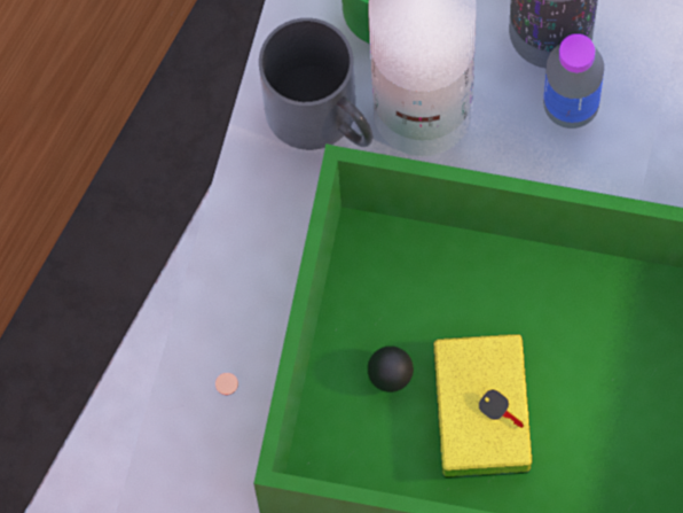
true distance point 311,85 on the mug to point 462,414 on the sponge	34 centimeters
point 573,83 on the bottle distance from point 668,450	32 centimeters
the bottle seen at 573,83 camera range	271 centimeters
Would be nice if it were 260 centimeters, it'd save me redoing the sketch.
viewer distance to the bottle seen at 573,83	271 centimeters
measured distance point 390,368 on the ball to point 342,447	8 centimeters
